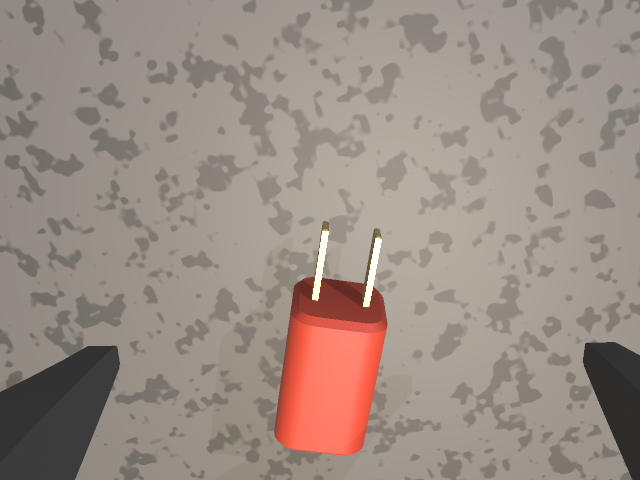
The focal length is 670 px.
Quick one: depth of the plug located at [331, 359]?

15.9 cm.

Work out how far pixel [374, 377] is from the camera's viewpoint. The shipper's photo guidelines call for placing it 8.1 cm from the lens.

16.3 cm.

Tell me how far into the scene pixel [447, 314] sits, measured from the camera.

18.2 cm.

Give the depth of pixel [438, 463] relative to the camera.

20.1 cm.

